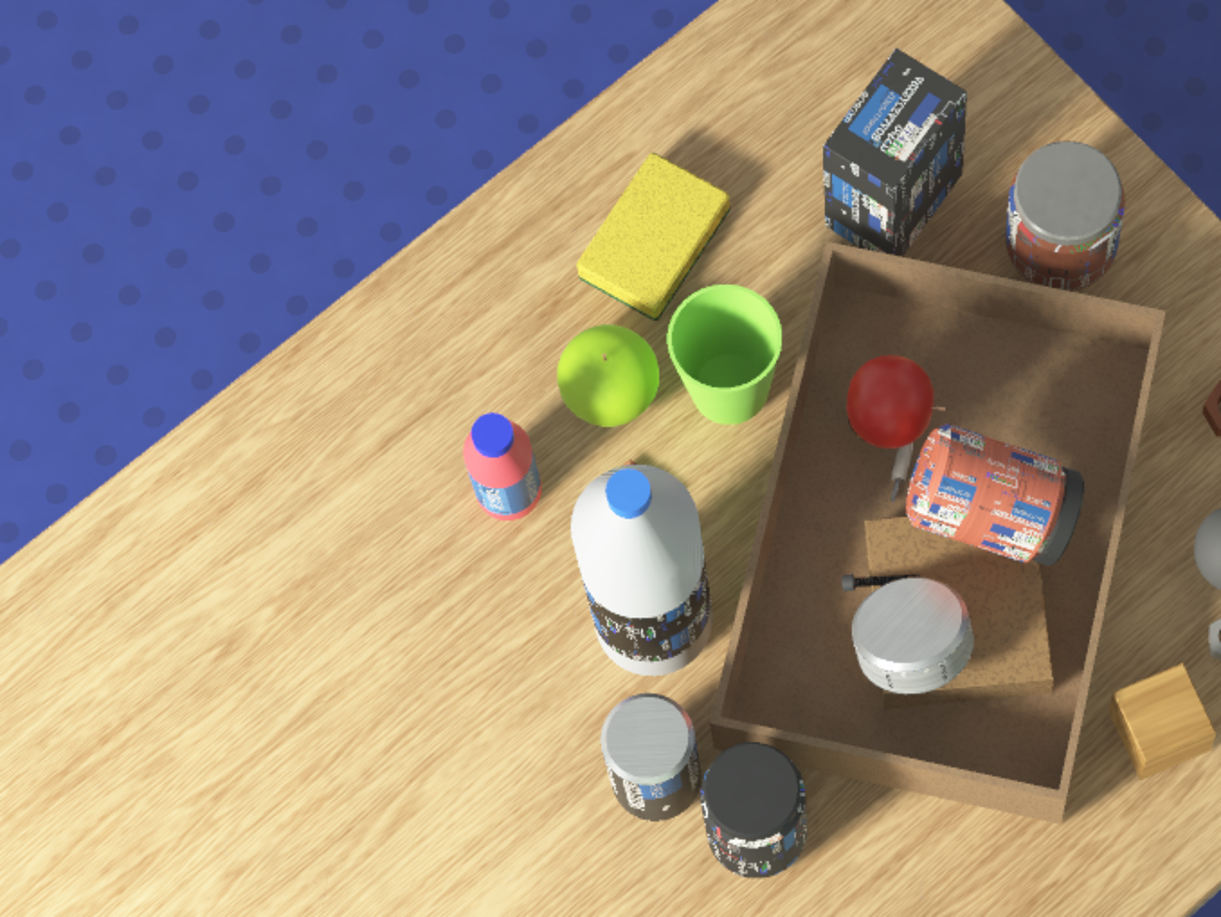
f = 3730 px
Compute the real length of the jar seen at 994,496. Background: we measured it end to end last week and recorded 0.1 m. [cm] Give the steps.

Actual size ≈ 10.0 cm (given)
So the length is 10.0 cm.
